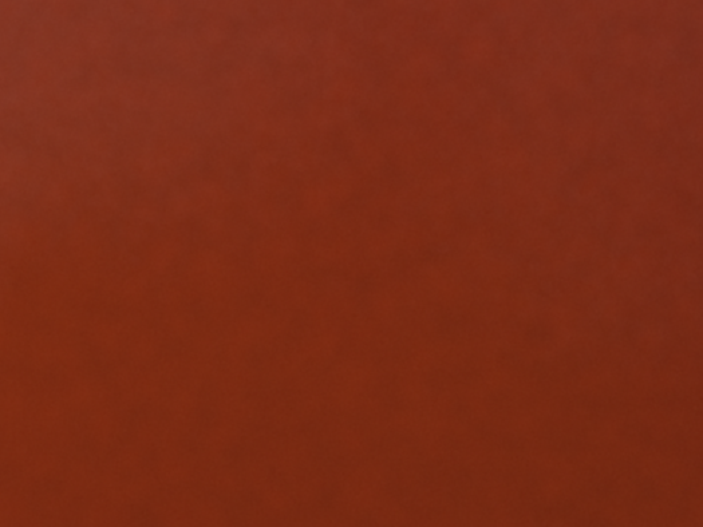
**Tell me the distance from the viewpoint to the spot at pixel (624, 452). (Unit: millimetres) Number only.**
269

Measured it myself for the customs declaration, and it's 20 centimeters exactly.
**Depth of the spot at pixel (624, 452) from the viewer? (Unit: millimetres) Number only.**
200

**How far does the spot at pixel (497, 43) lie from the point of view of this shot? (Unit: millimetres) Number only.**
181

